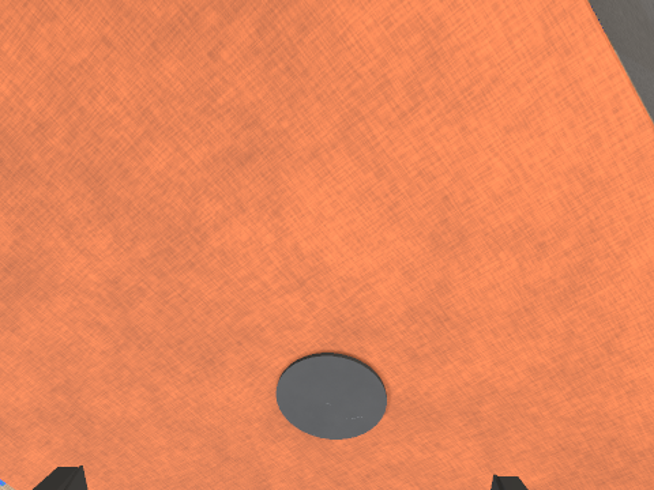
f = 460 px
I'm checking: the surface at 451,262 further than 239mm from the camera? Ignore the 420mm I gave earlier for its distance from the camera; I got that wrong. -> Yes.
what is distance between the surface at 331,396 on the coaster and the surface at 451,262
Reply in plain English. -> roughly 145mm
